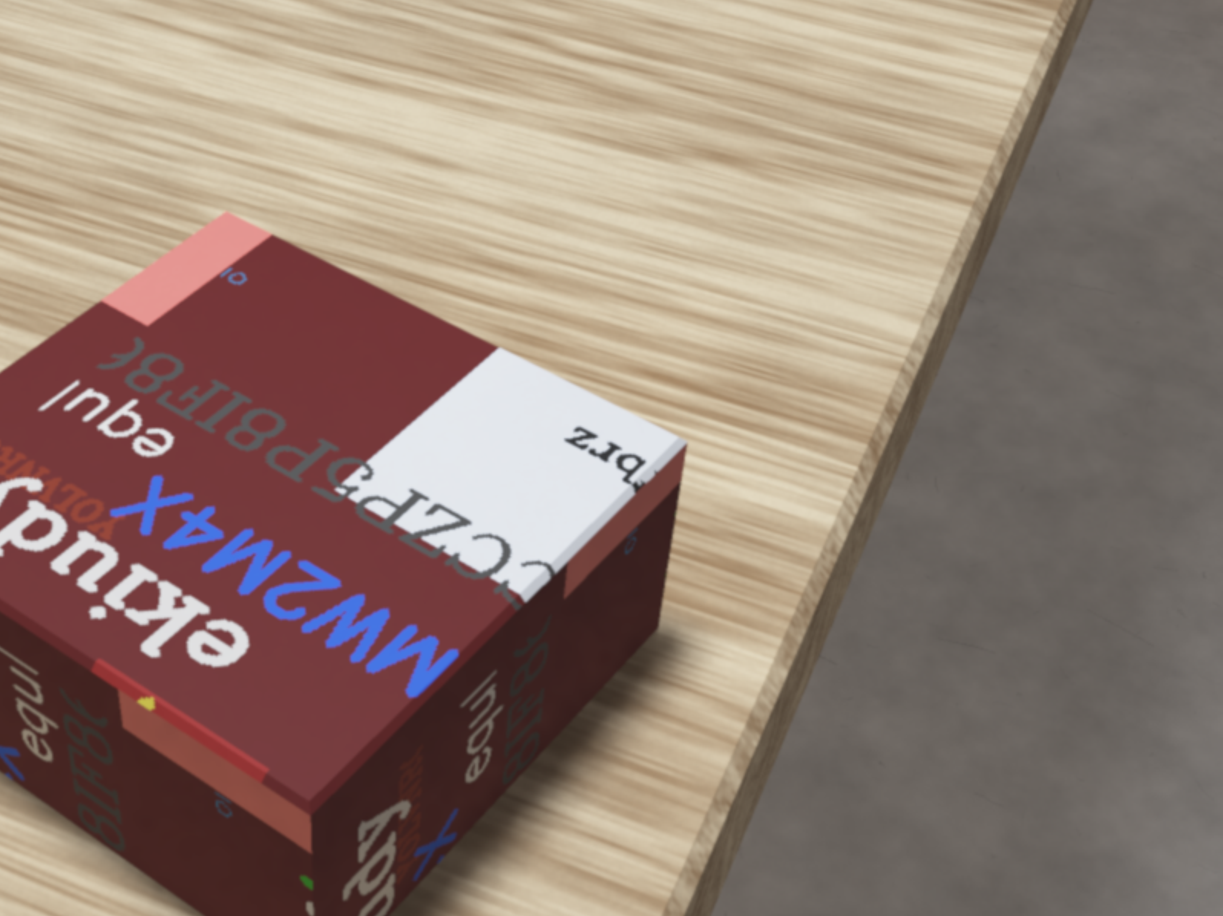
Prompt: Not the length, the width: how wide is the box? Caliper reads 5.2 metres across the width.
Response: It looks closer to 0.075 metres, so I'd double-check that 5.2 metres.

